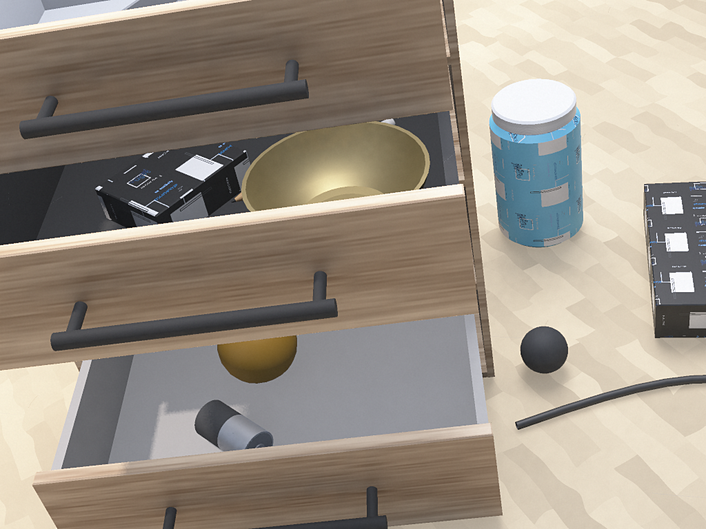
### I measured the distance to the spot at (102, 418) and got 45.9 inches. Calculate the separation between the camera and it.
45.9 inches

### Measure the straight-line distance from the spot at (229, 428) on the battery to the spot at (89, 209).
11.1 inches

